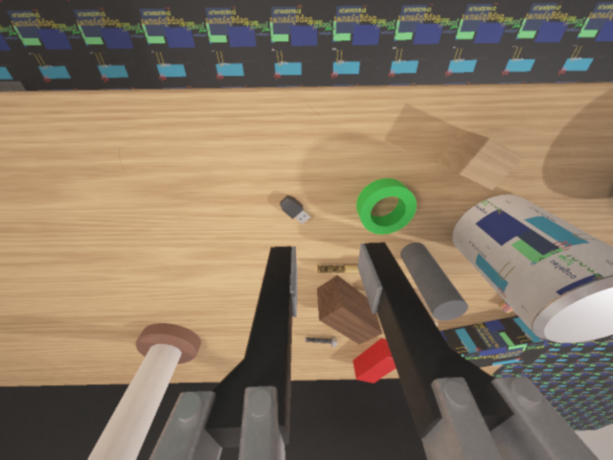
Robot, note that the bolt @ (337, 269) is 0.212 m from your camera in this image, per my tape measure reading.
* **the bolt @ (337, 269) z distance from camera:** 0.212 m
